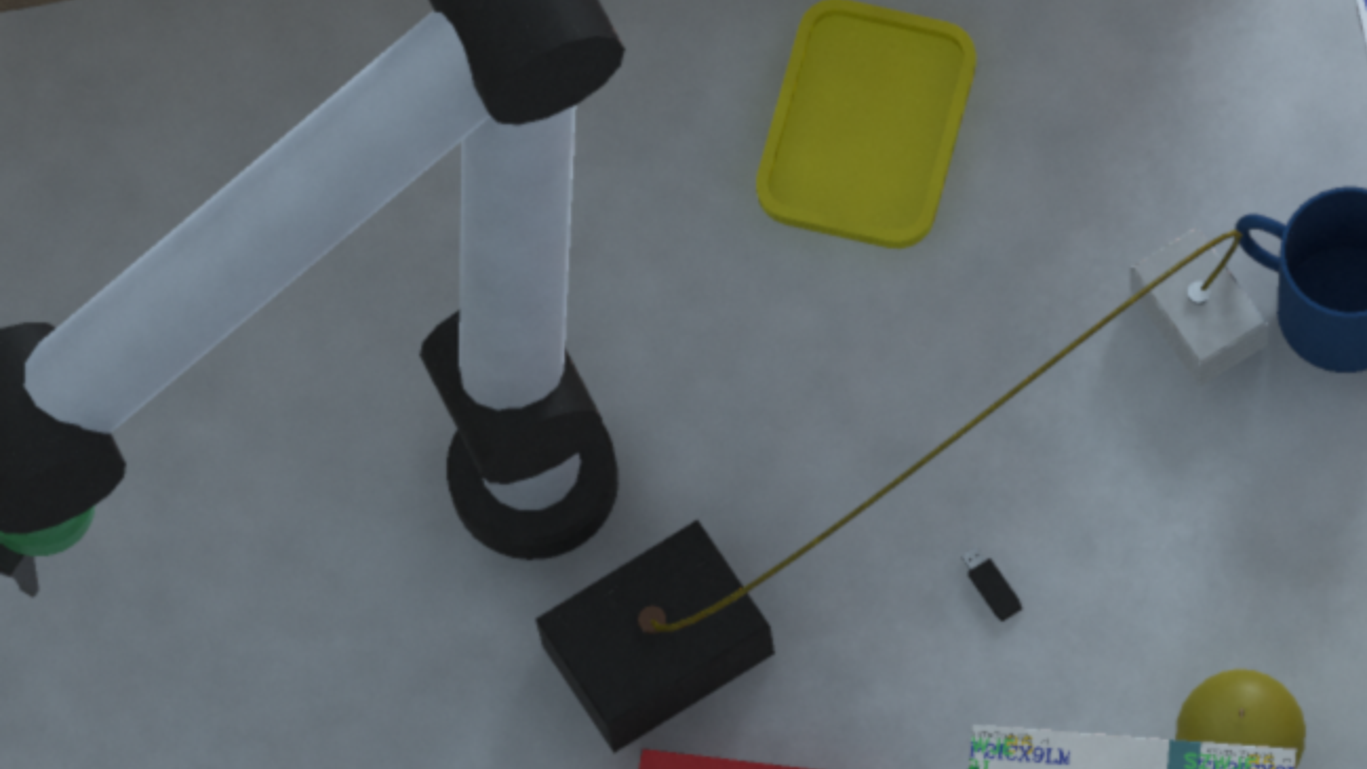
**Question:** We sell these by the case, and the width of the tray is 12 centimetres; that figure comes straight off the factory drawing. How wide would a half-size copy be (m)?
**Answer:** 0.06 m

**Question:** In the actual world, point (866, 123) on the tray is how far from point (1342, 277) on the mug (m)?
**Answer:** ~0.33 m

